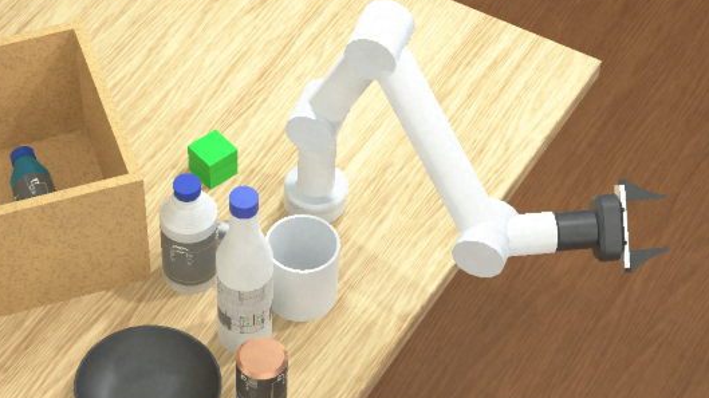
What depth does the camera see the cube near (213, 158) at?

2.01 meters

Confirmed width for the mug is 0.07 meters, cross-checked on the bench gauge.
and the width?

0.07 meters

